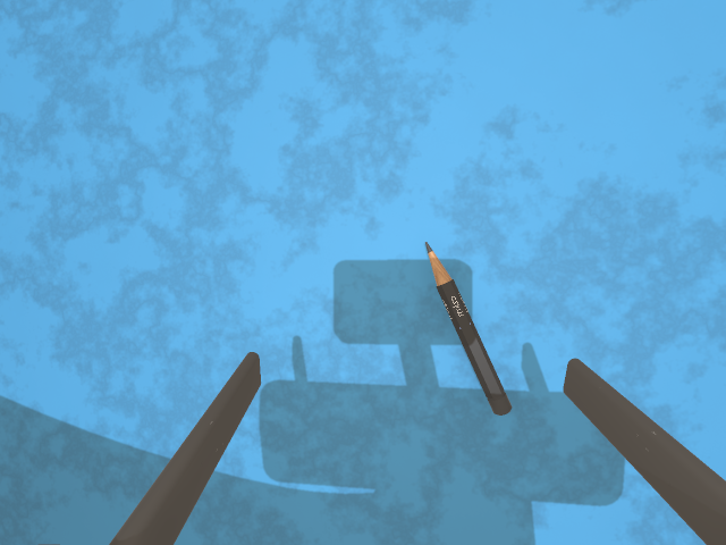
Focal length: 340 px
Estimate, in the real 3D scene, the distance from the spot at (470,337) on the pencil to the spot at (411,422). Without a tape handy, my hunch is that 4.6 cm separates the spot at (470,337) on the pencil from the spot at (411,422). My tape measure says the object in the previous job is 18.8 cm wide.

about 5.4 cm

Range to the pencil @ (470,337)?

about 16 cm

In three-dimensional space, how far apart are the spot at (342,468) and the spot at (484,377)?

about 8.8 cm

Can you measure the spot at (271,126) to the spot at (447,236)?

about 11 cm

